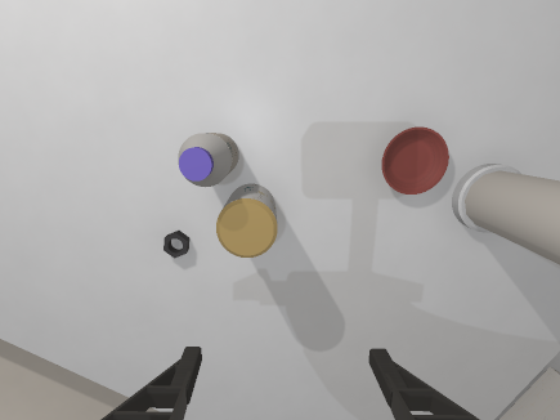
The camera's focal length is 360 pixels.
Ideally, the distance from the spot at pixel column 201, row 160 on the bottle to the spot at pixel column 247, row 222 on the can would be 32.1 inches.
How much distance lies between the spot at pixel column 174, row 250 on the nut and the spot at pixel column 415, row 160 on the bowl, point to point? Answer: 13.7 inches
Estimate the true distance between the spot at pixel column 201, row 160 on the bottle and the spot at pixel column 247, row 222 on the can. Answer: 3.3 inches
